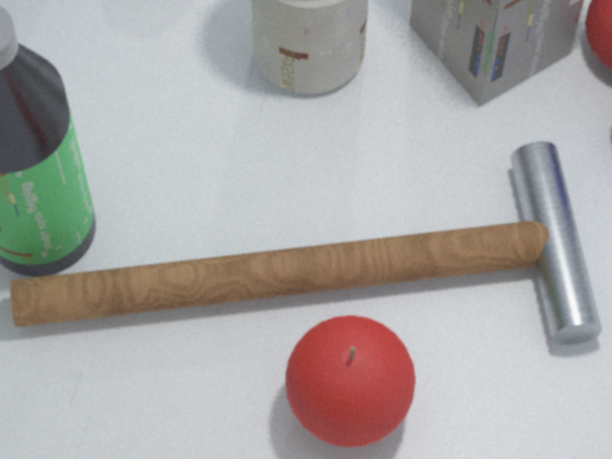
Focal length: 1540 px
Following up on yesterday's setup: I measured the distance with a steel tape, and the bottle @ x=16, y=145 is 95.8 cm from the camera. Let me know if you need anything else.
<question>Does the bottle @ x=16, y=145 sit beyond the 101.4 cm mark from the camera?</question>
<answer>No</answer>
